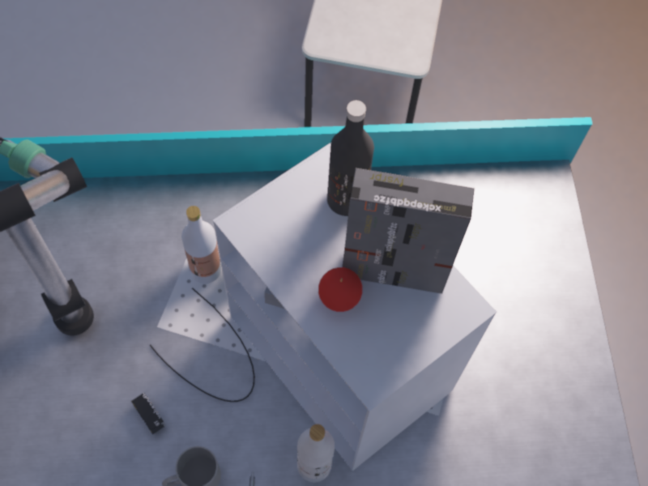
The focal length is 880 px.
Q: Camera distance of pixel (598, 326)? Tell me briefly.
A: 2.12 m, roughly.
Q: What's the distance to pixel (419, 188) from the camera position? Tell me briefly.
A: 1.36 m, roughly.
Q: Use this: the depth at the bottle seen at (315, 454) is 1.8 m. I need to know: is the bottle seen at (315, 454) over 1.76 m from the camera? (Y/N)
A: Y
